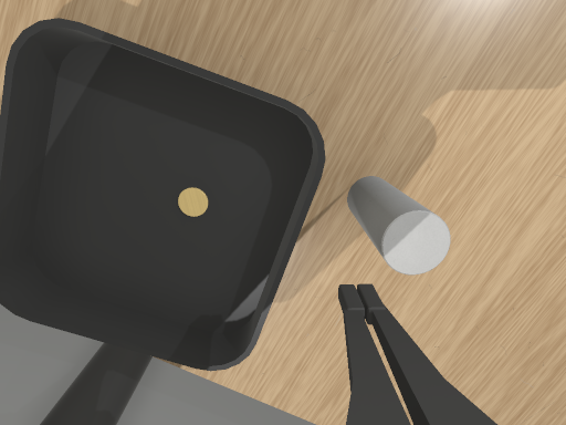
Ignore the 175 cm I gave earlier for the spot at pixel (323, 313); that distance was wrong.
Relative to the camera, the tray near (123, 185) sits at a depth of 22.2 cm.
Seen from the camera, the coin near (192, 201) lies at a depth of 22.3 cm.
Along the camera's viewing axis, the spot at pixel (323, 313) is 25.3 cm out.
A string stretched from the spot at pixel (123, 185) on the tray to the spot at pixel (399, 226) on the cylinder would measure 17.5 cm.
